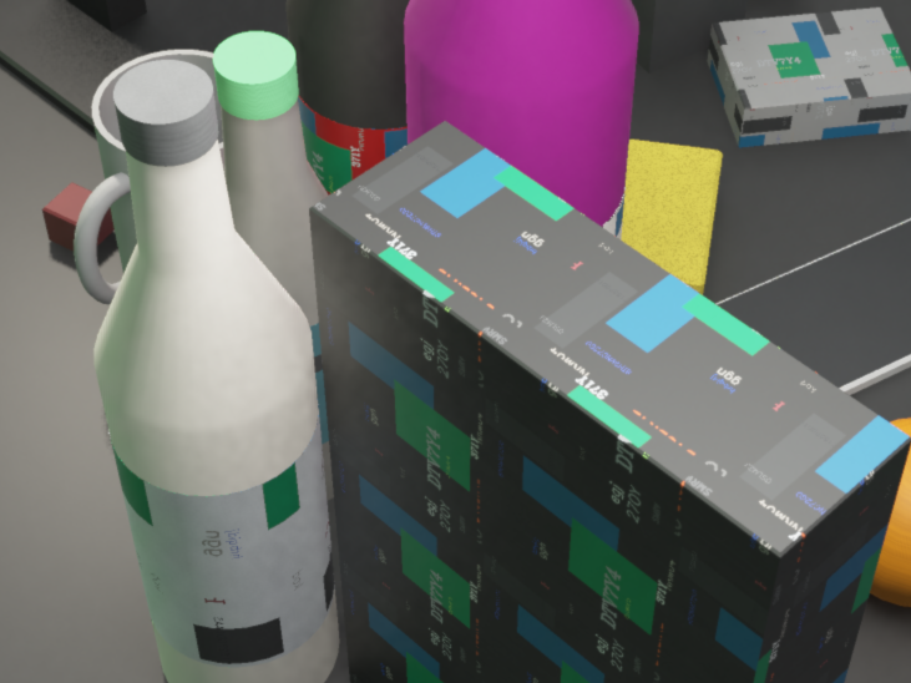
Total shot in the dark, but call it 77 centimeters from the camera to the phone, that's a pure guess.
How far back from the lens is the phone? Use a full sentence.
The phone sits 94 centimeters from the camera.
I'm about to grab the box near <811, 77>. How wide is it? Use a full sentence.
The width of the box near <811, 77> is 10.2 centimeters.
